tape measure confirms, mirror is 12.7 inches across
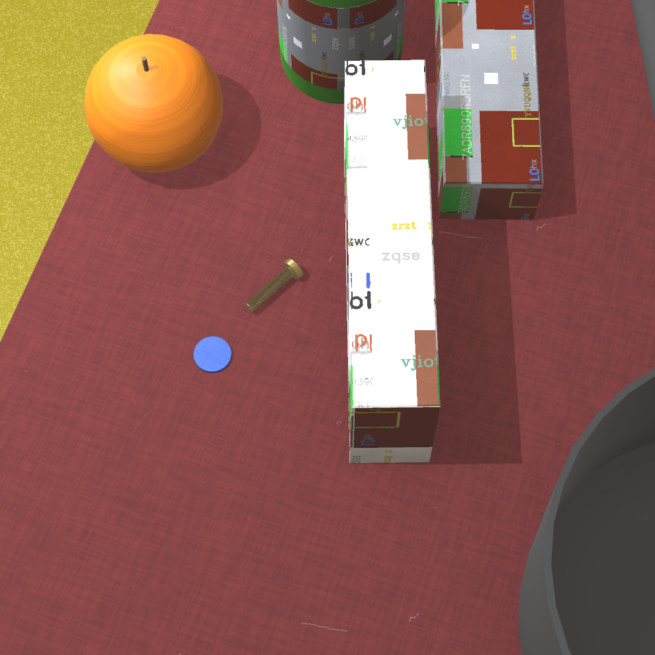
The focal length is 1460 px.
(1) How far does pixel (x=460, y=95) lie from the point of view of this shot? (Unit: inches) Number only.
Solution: 29.7
